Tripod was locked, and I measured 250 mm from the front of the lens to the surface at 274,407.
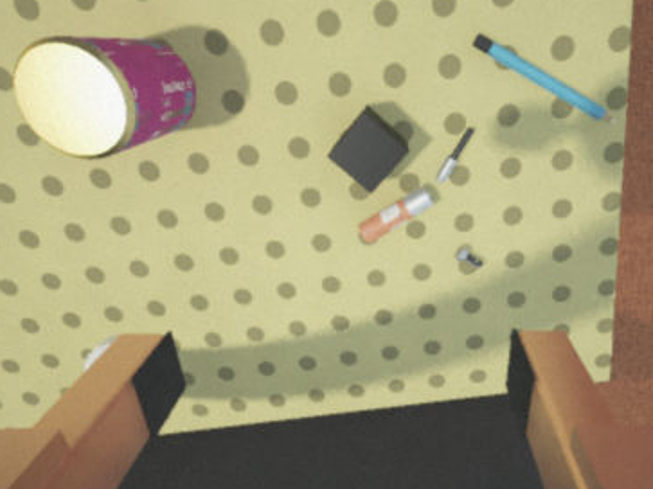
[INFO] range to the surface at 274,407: 250 mm
